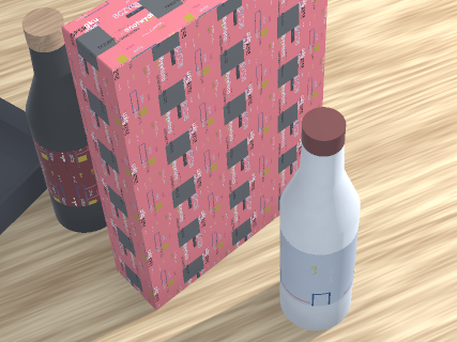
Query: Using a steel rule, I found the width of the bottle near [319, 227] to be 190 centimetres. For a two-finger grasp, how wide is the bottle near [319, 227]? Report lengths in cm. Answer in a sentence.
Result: I think there's been a mix-up: it looks like 5.7 centimetres, not 190 centimetres.
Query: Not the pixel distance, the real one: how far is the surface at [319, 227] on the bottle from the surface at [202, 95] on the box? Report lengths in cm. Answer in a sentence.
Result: It's about 12.7 centimetres.
